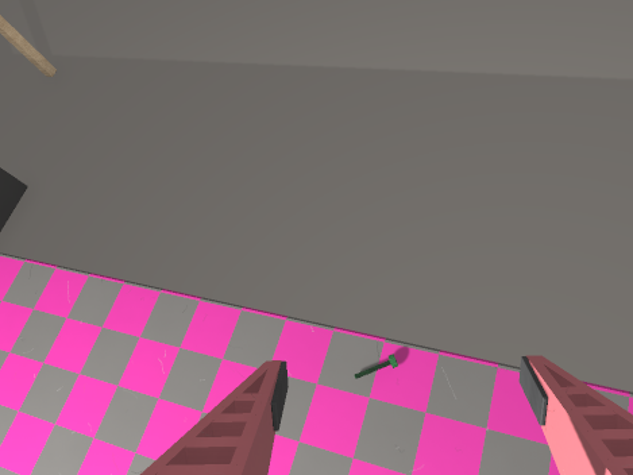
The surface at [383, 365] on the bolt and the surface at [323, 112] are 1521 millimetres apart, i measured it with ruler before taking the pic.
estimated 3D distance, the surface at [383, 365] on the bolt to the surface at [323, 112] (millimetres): 1521
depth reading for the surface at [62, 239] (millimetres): 1931
